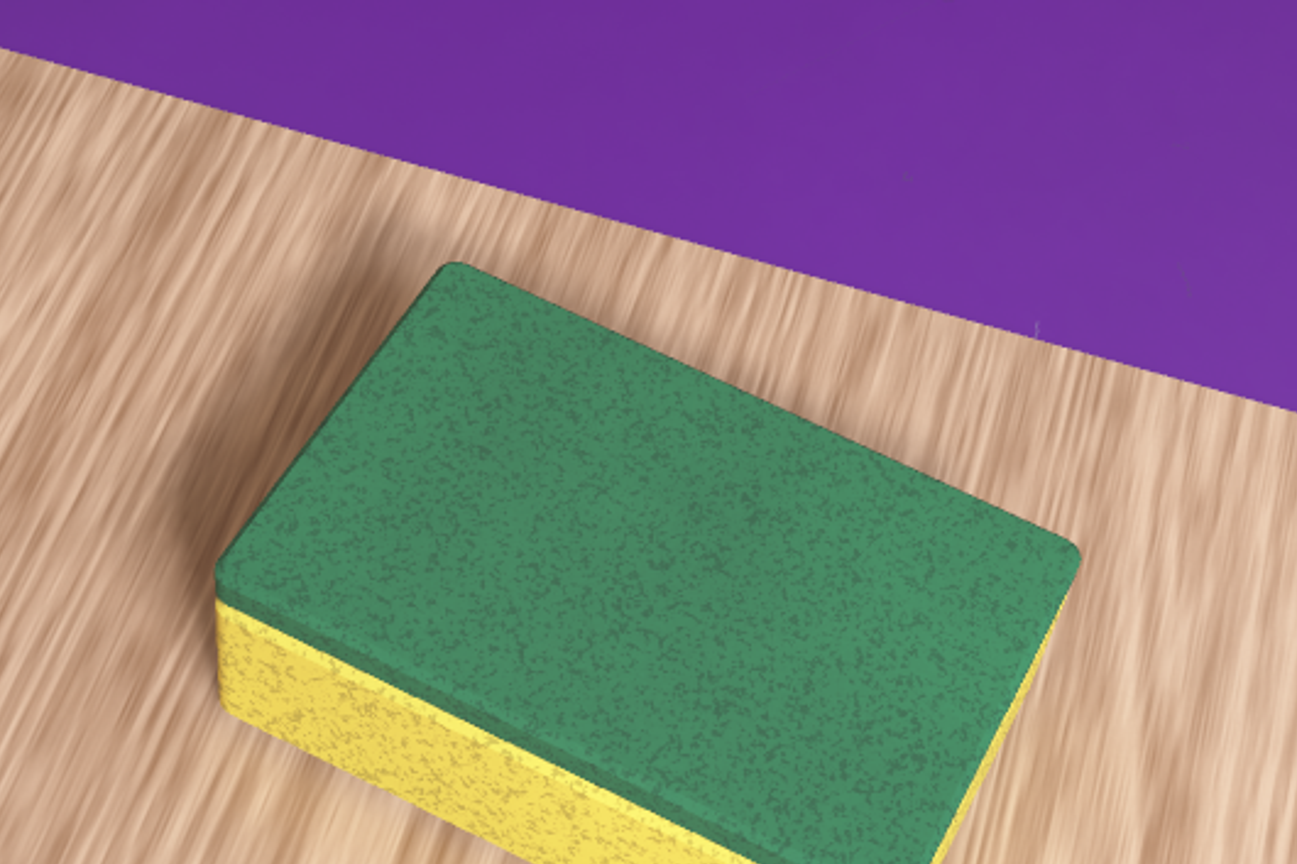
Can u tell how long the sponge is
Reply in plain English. Approximately 9.2 cm.
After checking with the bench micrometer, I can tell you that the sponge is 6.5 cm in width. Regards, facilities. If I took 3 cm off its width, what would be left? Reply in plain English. It works out to 3.5 cm.
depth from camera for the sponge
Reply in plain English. The depth is 32.7 cm.
